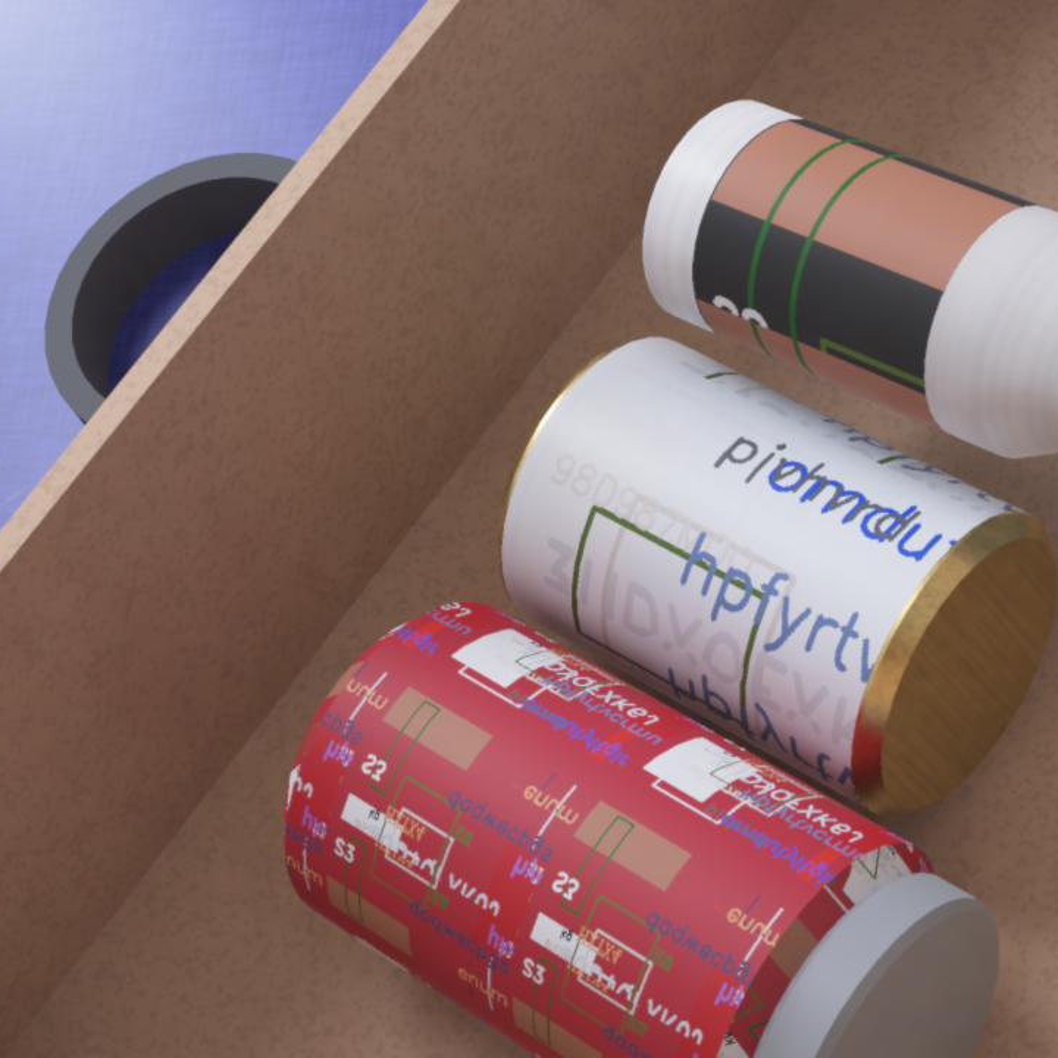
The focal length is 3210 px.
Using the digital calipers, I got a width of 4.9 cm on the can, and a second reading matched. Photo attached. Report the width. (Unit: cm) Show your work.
Real span ~ 4.9 cm, as given
So the width is 4.9 cm.
